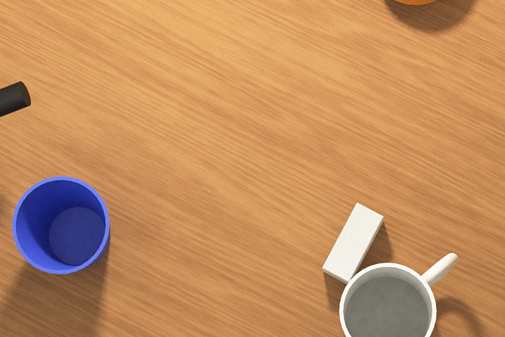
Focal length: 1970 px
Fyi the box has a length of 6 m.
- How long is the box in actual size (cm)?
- That 6 m doesn't fit this picture. I'd estimate 6cm.
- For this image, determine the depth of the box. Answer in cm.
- 165cm
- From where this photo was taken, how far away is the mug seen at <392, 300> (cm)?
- 168cm
